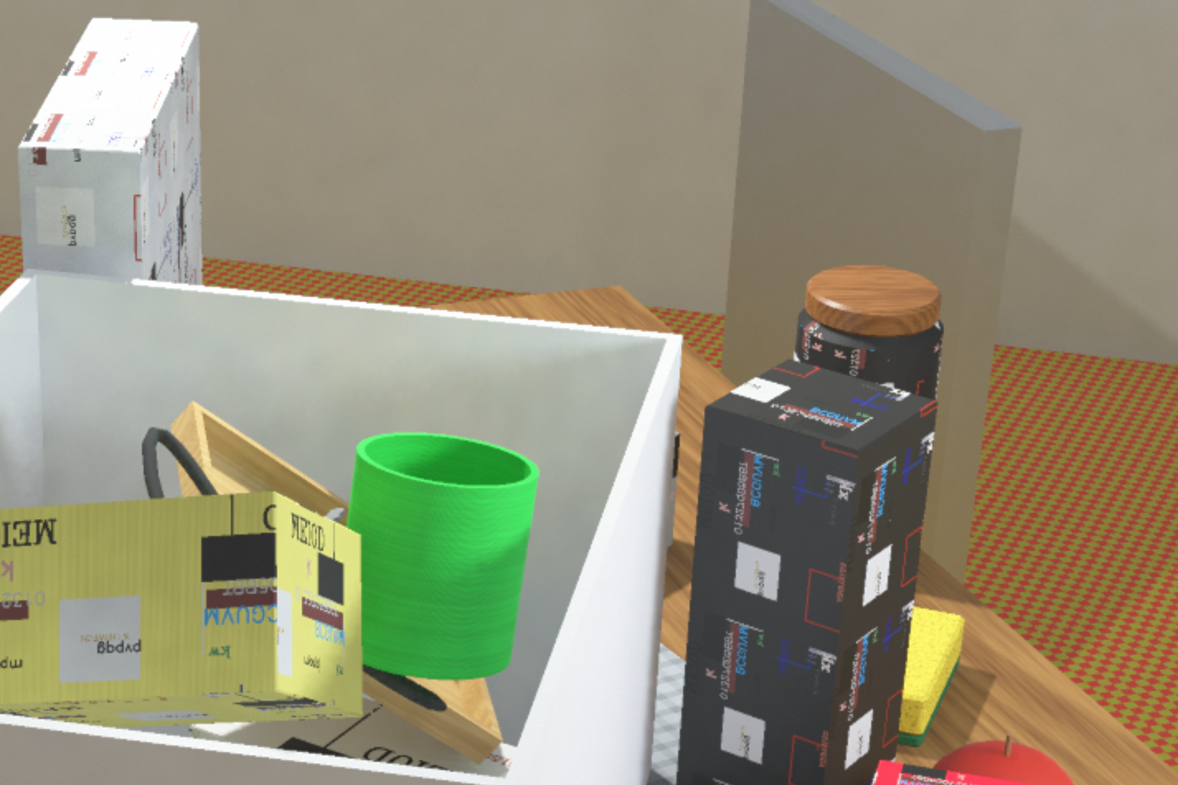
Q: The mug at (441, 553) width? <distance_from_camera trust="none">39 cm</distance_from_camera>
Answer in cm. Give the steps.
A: Distance: about 107.7 cm
Endpoints: (360, 545), (523, 570)
Span in pixels = sqrt((523 - 360)^2 + (570 - 545)^2) = 165 px
Focal length: about 2850 px
Real span = distance * span in pixels / focal length = 107.7 * 165 / 2850 = 6.2 cm
